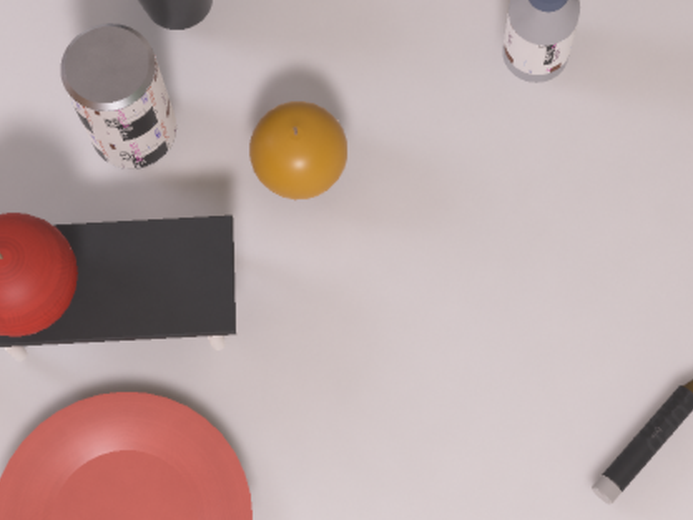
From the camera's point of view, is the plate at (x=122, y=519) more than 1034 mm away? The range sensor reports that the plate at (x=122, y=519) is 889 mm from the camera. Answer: No.
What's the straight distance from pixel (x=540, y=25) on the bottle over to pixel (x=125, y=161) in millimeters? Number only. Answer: 256
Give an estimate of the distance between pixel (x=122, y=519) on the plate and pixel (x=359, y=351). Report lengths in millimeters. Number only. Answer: 164
